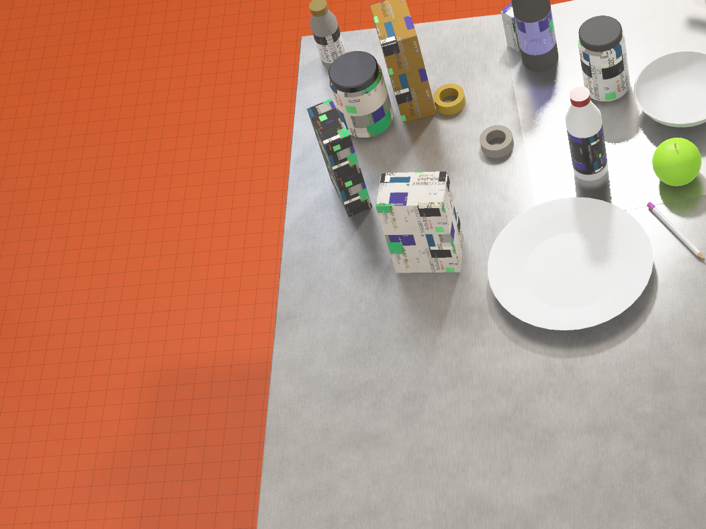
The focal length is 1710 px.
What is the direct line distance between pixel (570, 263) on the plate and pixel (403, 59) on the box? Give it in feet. 1.4
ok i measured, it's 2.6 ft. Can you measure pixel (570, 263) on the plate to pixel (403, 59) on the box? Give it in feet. 2.6
